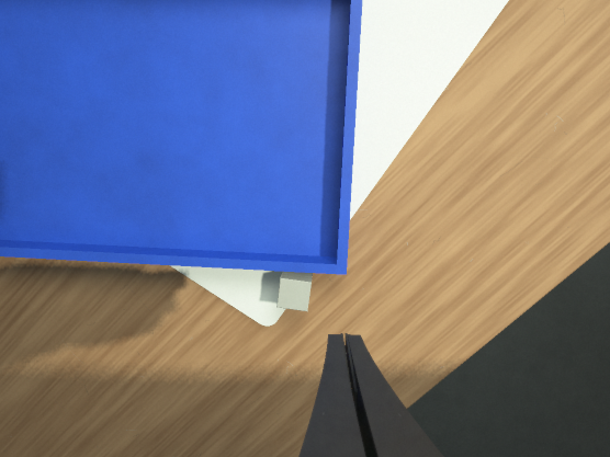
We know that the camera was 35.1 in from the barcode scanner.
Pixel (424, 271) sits 10.7 in from the camera.
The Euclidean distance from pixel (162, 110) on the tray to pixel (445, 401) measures 44.9 in.
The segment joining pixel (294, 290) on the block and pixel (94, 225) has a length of 5.7 in.
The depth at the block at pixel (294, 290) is 10.1 in.
